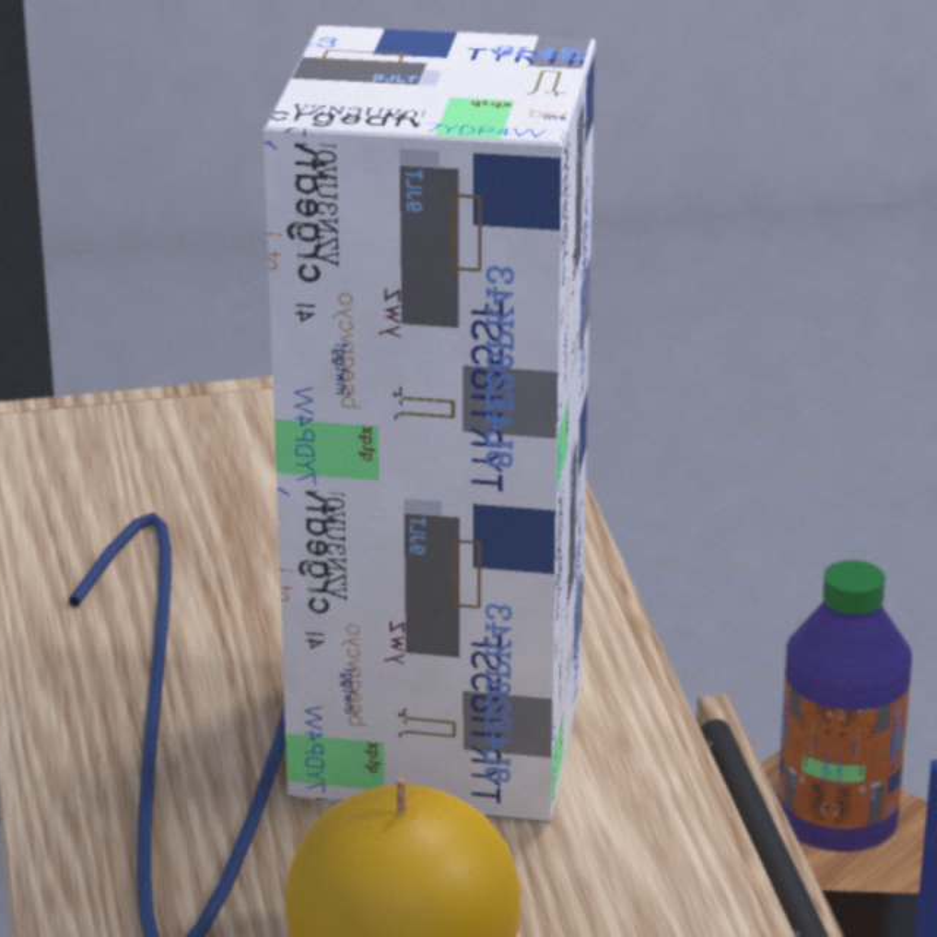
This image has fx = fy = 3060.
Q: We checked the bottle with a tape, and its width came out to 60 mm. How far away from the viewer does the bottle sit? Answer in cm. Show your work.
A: Real size ≈ 6.0 cm (your figure)
Edge pixels: (784, 701), (906, 710)
Size in the image = √((906 − 784)² + (710 − 701)²) = 122 px
Distance = focal length × real size ÷ size in the image = 3060 × 6.0 ÷ 122 = 150.5 cm
